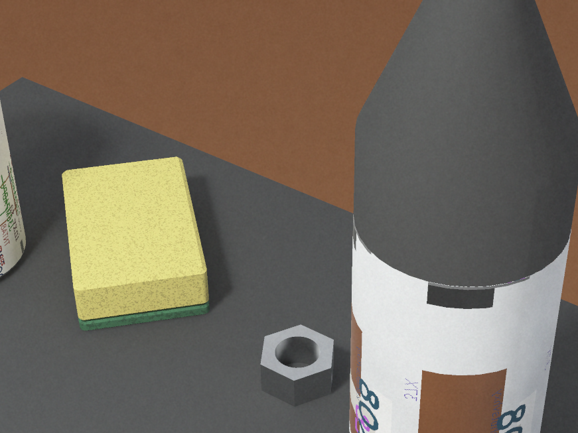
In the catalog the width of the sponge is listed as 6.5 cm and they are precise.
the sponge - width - 6.5 cm
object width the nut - 3.4 cm
